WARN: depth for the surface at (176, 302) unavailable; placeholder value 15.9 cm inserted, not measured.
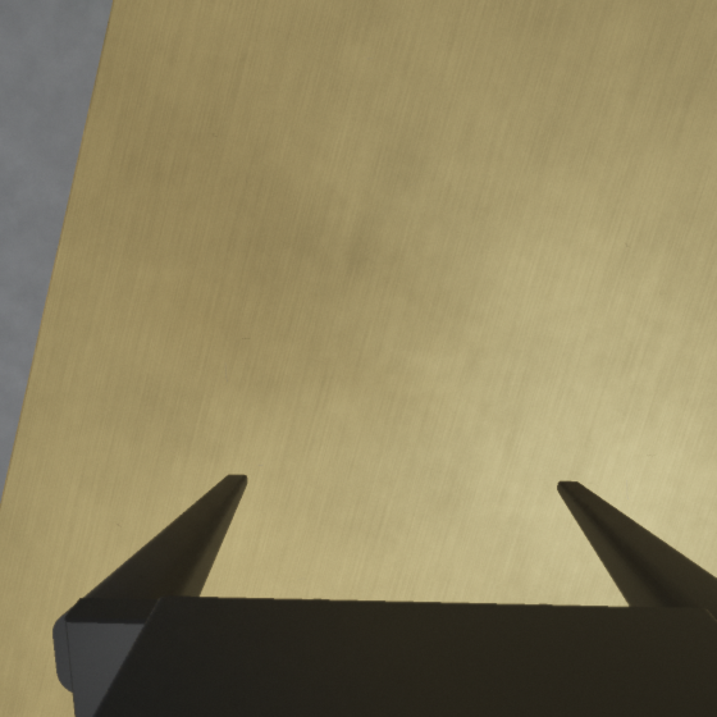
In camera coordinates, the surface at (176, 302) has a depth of 24.4 cm.
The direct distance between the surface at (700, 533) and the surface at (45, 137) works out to 117.8 cm.
